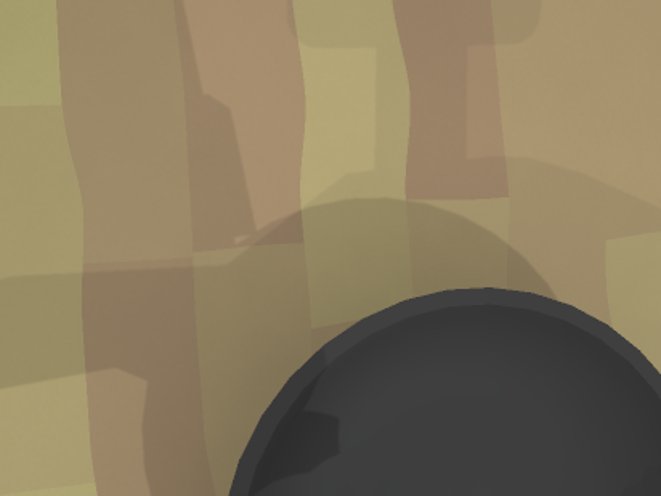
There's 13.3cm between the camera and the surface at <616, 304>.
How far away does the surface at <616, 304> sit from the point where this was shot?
13.3cm

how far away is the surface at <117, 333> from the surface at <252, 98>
4.5cm

